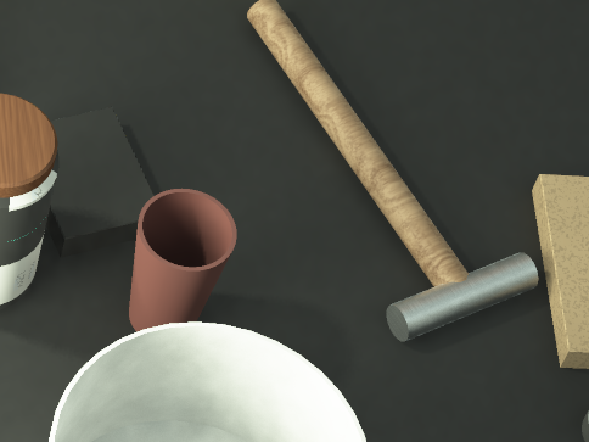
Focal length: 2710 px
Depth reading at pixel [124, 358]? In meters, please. 1.71 metres
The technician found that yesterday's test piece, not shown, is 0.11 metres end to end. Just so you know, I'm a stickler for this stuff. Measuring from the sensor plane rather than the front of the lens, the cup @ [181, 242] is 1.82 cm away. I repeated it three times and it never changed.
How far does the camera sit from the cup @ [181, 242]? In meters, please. It looks closer to 1.82 metres, so I'd double-check that 1.82 cm.
